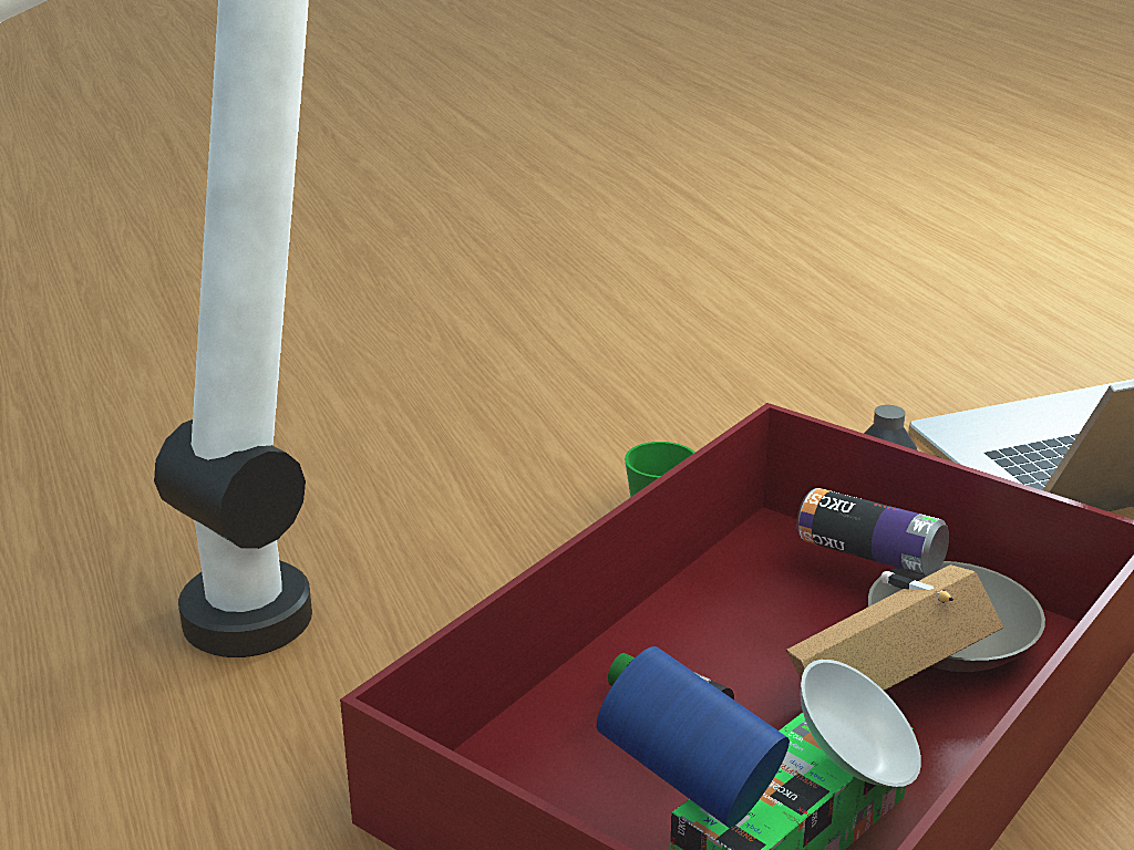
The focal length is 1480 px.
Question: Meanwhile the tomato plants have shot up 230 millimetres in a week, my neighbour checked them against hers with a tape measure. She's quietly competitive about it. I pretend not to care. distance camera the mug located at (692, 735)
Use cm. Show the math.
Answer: Real span ≈ 12.5 cm
Edge pixels: (616, 681), (767, 789)
Apparent span = √((767 - 616)² + (789 - 681)²) = 186 px
Distance from the camera = focal length × real span / apparent span = 1480 × 12.5 / 186 = 99.5 cm
